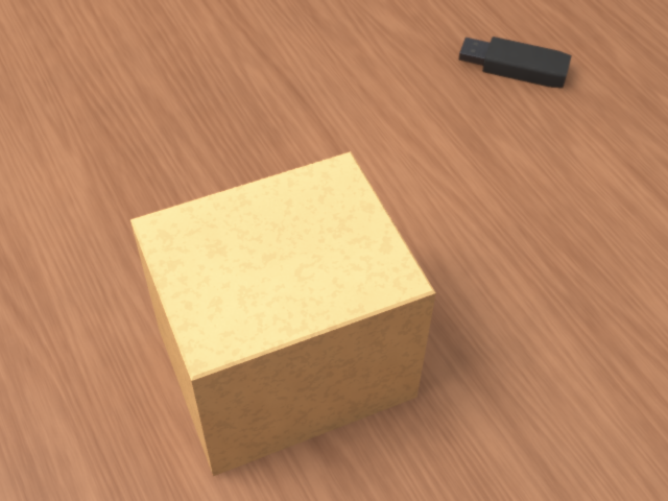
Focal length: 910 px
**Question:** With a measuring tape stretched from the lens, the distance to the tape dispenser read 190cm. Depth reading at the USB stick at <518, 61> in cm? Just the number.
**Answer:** 41.1

